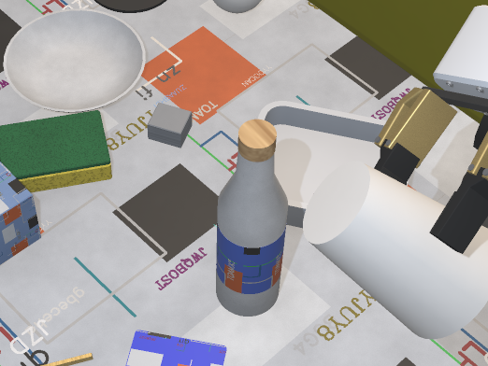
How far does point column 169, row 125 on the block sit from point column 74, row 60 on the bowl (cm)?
15.4 cm.
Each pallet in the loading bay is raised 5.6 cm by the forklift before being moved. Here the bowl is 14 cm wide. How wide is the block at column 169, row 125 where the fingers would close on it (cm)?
3.9 cm.
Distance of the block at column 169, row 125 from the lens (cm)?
107.4 cm.
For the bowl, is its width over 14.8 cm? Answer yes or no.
No.
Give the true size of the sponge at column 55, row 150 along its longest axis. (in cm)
9.9 cm.
